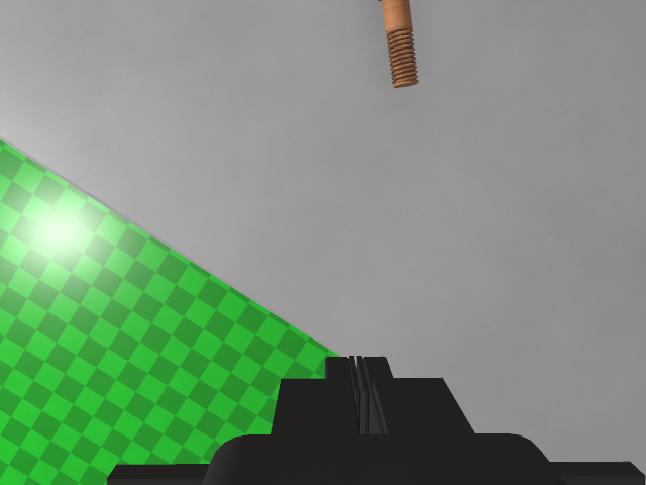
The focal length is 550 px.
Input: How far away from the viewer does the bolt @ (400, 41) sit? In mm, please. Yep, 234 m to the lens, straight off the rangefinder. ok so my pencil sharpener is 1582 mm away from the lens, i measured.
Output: That 234 m doesn't fit this picture. I'd estimate 234 mm.
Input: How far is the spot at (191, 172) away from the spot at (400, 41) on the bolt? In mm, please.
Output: 110 mm.
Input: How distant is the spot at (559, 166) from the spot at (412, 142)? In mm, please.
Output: 69 mm.
